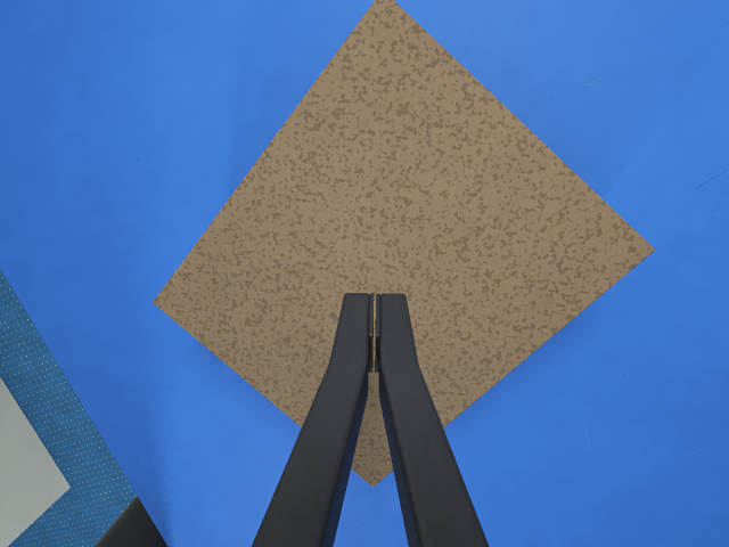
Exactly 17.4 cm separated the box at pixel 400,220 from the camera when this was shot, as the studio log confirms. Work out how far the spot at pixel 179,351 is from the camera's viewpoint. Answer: 29.8 cm
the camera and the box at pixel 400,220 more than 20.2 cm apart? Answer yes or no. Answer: no
